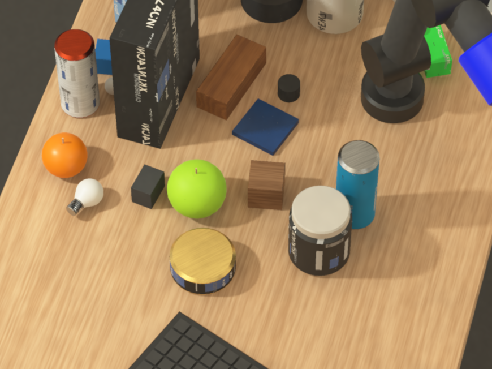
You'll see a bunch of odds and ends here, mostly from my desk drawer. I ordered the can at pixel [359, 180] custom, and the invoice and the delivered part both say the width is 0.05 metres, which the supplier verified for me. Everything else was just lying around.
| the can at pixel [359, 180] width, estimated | 0.05 metres |
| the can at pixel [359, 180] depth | 2.72 metres |
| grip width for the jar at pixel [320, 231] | 0.08 metres |
